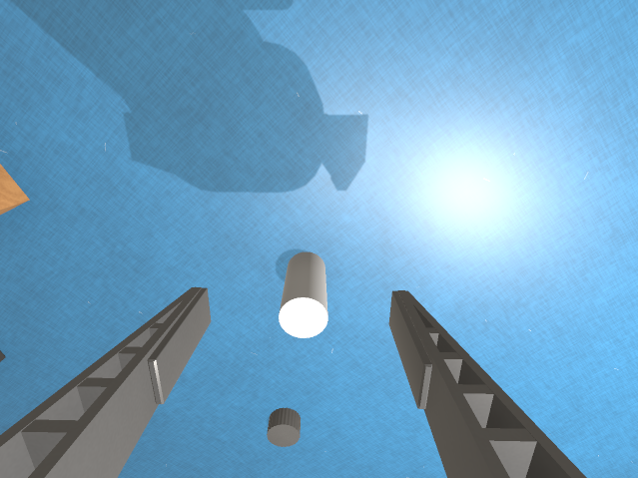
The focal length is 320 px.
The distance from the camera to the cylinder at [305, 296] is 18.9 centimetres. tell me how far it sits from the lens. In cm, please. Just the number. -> 18.9
